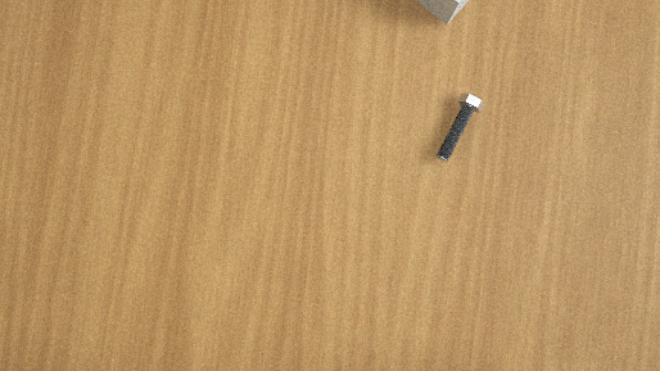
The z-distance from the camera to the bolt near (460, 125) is 164 mm.
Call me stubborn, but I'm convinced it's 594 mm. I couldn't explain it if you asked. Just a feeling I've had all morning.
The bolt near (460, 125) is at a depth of 164 mm.
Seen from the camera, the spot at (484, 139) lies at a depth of 169 mm.
